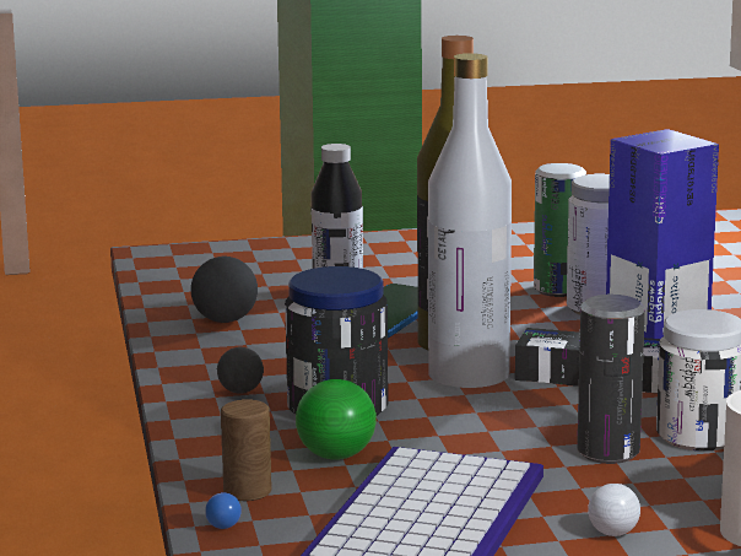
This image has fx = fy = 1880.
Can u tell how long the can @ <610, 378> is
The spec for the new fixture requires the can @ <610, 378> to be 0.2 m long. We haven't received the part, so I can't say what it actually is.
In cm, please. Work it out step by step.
Depth ≈ 155.4 cm
Opposite edges: (607, 463), (613, 295)
Size in the image = √((613 − 607)² + (463 − 295)²) = 168 px
True size = depth × size in the image ÷ focal length = 155.4 × 168 ÷ 1880 = 13.9 cm
